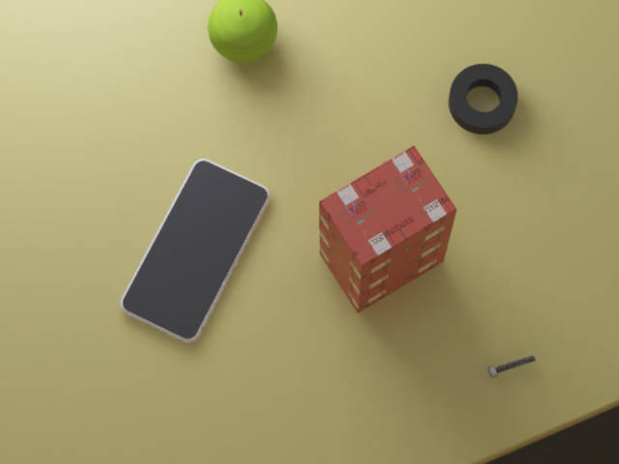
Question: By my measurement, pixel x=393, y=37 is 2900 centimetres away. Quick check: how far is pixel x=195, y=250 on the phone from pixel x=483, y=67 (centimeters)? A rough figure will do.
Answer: 31 centimetres

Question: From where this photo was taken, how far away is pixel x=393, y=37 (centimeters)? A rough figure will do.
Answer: It looks closer to 157 centimetres, so I'd double-check that 2900 centimetres.

